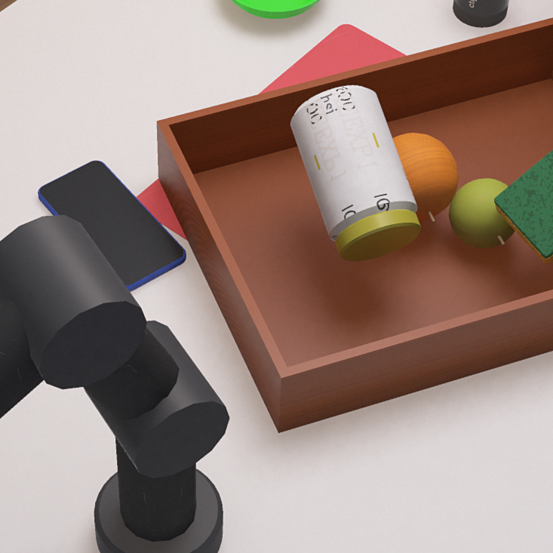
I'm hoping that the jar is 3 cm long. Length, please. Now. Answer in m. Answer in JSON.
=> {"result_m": 0.14}
